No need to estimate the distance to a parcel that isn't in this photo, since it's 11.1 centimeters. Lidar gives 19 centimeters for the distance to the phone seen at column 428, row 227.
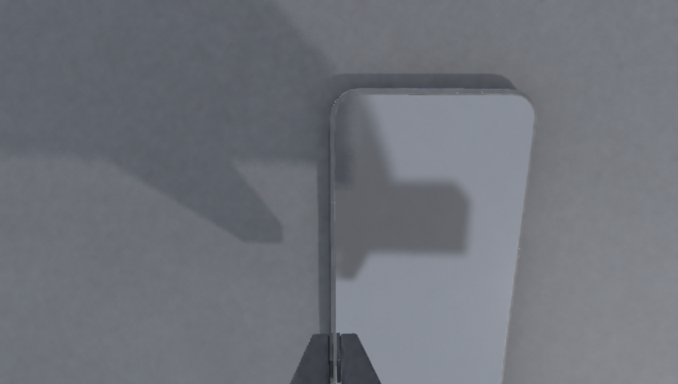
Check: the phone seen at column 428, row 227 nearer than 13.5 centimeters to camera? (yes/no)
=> no
